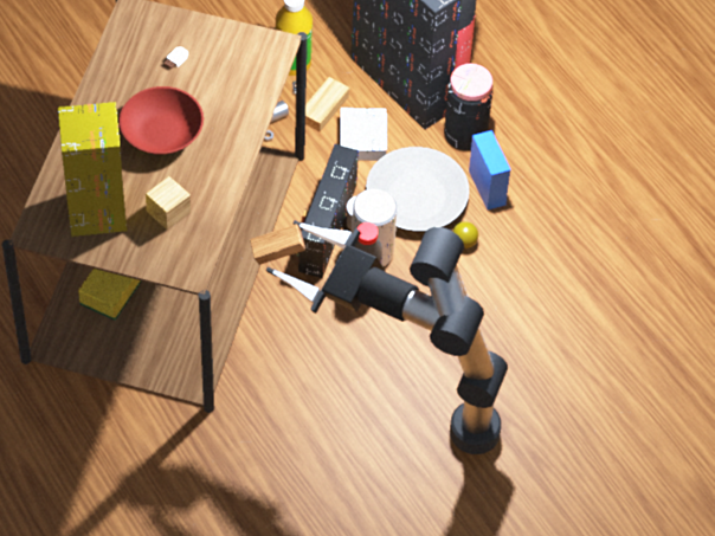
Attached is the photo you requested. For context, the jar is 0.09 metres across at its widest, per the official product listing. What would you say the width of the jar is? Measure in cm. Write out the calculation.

Physical span ~ 9.0 cm (given)
Answer: 9.0 cm
